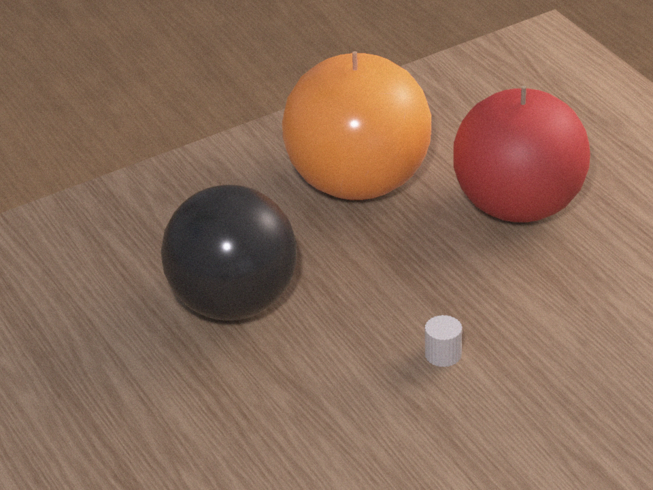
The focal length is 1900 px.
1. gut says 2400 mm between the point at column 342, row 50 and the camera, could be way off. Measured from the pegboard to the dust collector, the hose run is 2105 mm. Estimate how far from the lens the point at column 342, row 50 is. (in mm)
Roughly 2353 mm
